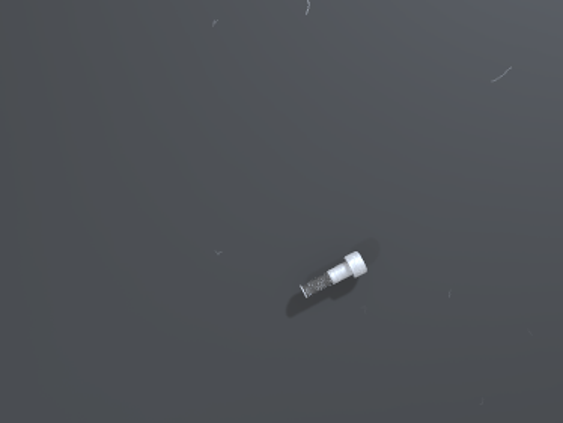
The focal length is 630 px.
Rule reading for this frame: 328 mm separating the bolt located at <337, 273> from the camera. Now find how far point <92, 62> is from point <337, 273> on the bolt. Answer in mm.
169 mm
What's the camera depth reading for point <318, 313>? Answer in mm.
337 mm
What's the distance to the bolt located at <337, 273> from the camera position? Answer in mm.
328 mm
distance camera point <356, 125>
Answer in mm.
340 mm
